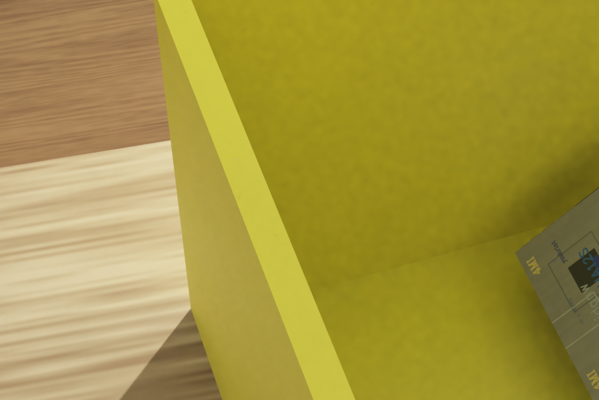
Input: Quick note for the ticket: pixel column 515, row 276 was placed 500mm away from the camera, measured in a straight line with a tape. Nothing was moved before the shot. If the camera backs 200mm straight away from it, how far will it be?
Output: 700mm.
